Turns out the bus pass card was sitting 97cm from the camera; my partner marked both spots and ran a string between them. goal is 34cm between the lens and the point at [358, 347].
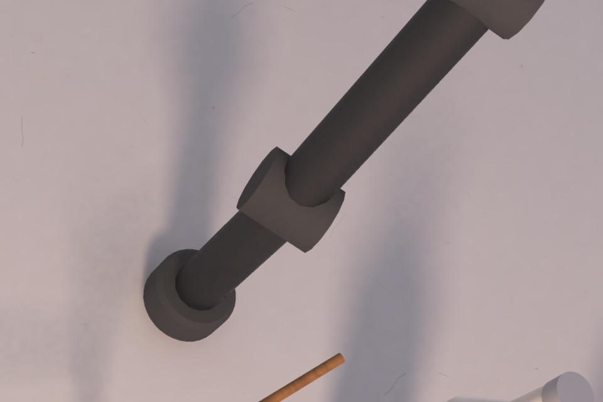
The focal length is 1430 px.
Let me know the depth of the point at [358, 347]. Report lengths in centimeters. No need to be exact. 125cm
